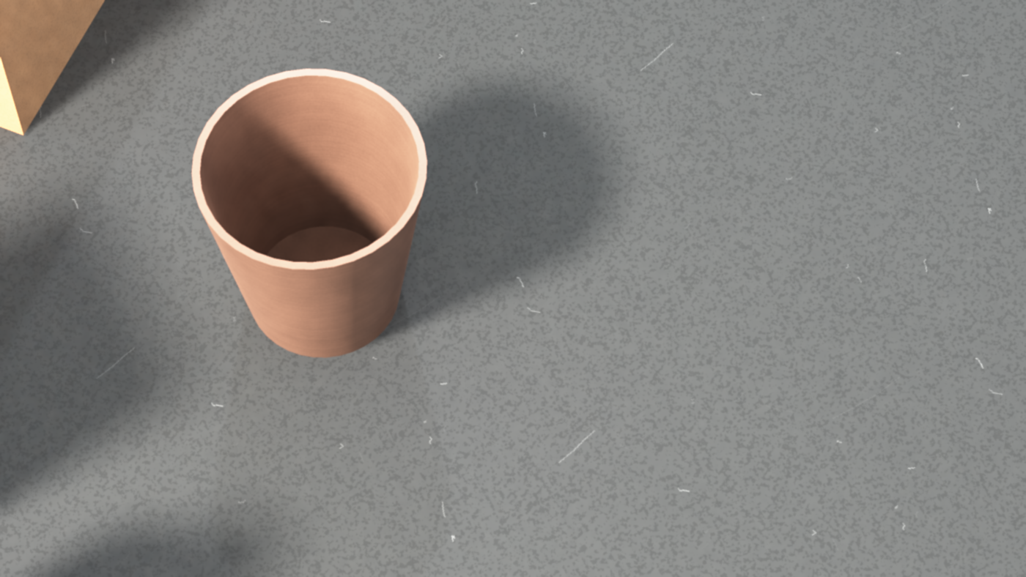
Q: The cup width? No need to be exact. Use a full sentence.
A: For the cup, the width is 9 cm.
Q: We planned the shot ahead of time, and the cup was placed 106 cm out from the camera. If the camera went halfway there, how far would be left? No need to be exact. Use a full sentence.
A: That comes to 53 cm.
